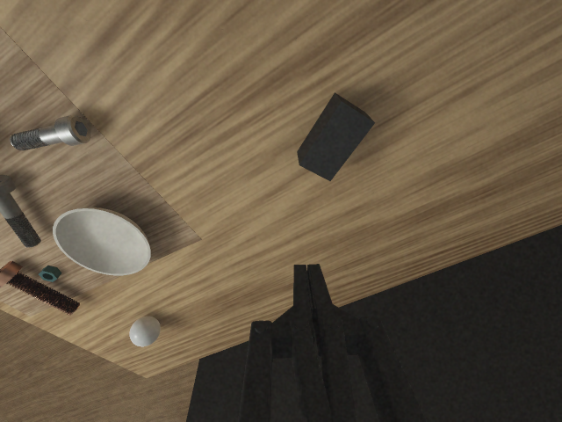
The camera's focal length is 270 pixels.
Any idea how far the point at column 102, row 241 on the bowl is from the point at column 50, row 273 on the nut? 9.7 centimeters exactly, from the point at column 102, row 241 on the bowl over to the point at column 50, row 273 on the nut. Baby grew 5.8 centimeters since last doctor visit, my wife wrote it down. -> 9.7 centimeters
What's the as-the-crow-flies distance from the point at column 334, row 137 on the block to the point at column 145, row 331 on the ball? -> Around 38.2 centimeters
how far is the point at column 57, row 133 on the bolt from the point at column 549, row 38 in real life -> Around 41.7 centimeters
